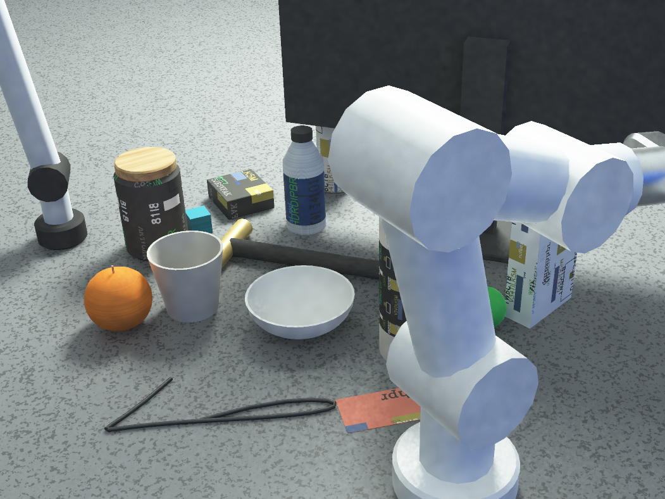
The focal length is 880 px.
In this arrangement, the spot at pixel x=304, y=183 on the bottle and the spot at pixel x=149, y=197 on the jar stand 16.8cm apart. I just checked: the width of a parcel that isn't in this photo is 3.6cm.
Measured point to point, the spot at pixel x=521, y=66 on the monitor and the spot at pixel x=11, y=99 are 52cm apart.
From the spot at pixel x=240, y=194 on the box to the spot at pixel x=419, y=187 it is 59.9cm.
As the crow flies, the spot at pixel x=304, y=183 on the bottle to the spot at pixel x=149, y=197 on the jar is 16.8cm.
